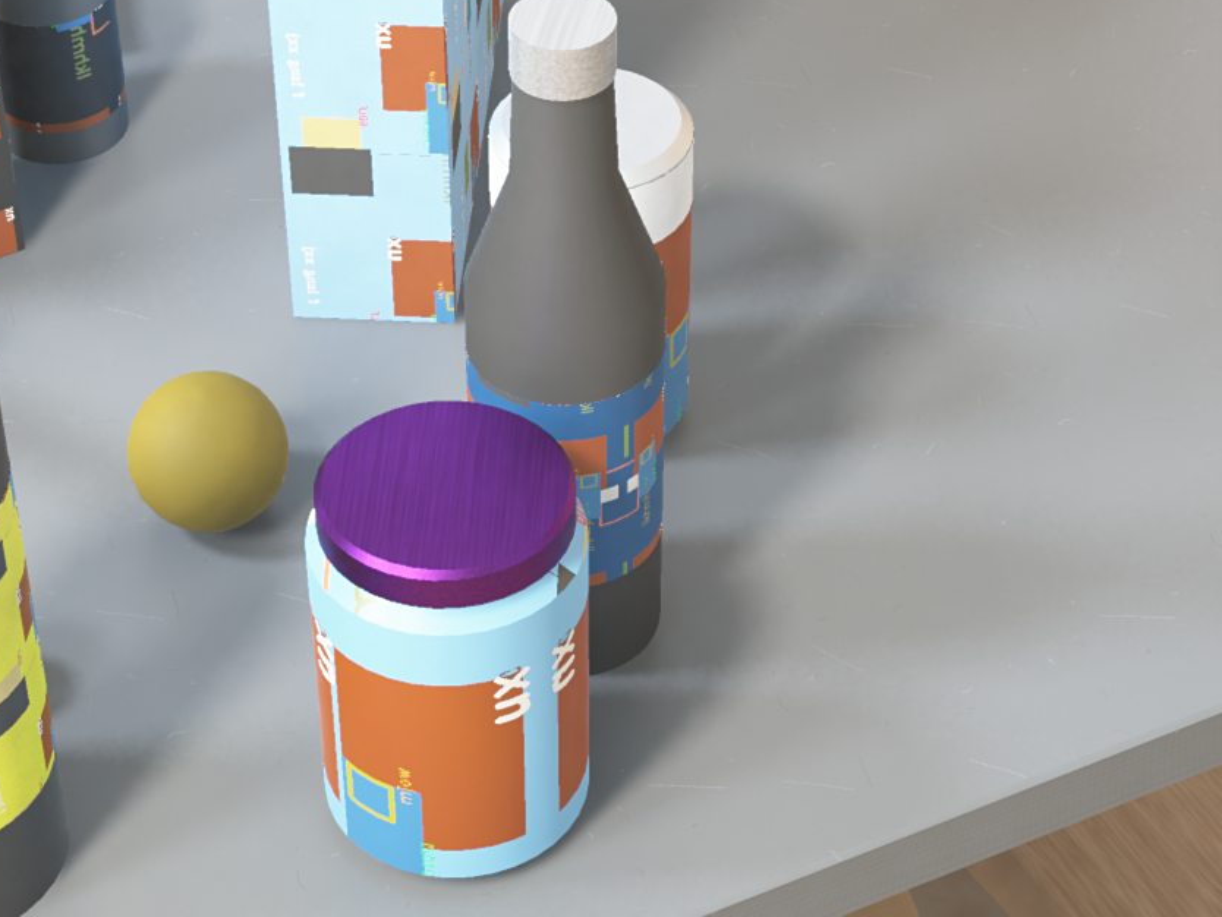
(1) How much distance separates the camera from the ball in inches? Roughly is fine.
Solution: 41 inches
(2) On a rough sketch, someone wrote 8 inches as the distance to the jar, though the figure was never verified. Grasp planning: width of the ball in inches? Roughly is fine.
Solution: 2 inches
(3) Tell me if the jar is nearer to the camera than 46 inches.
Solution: Yes
